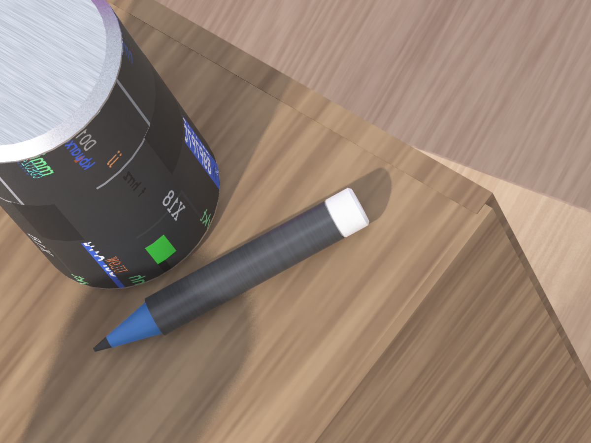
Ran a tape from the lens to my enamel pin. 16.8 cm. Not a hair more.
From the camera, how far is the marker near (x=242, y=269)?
about 90.8 cm
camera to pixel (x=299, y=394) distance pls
about 89.4 cm
